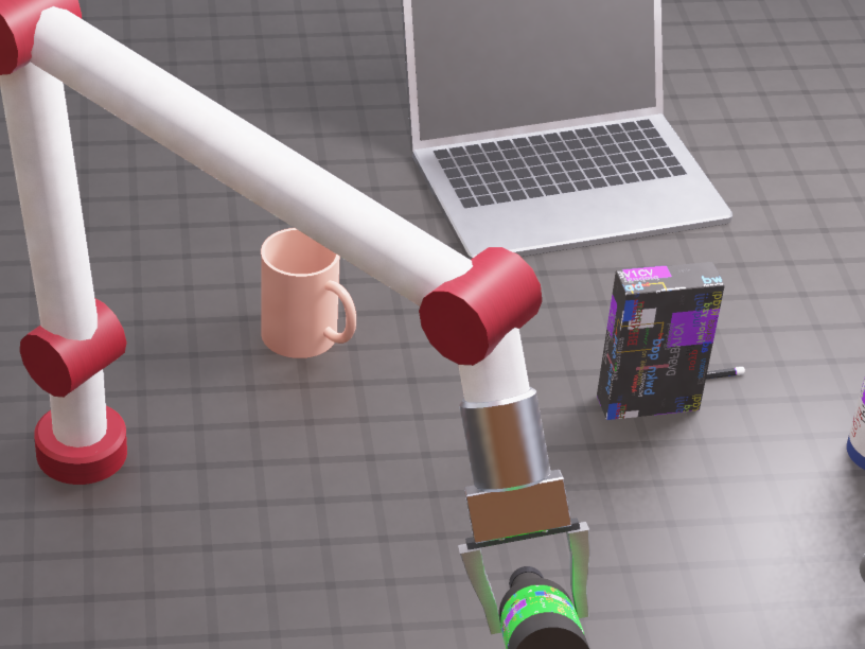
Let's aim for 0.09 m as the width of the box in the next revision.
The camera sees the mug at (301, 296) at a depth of 1.96 m.
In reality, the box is 0.1 m wide.
